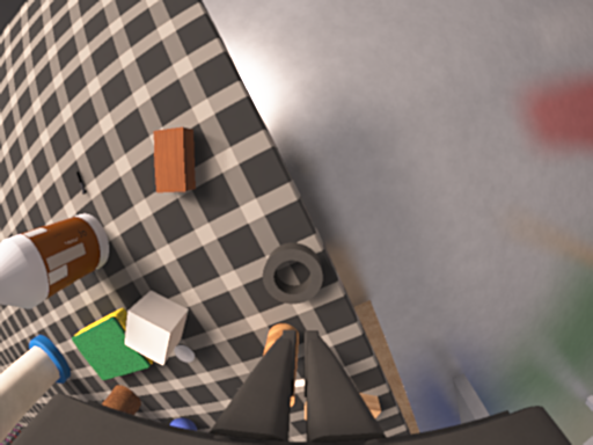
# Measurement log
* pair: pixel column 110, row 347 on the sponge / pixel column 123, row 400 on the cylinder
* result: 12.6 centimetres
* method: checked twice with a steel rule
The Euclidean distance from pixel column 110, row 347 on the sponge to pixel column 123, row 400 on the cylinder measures 12.6 centimetres.
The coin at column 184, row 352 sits 34.1 centimetres from the camera.
